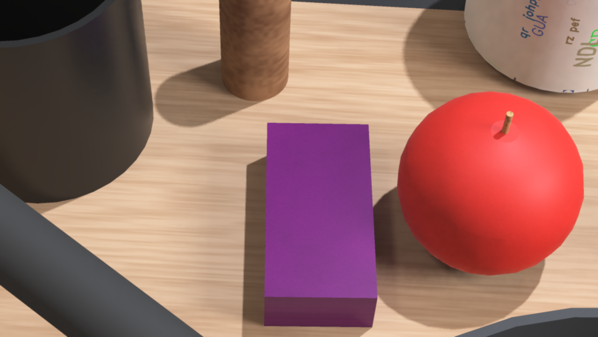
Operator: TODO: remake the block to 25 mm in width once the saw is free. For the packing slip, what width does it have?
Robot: 42 mm
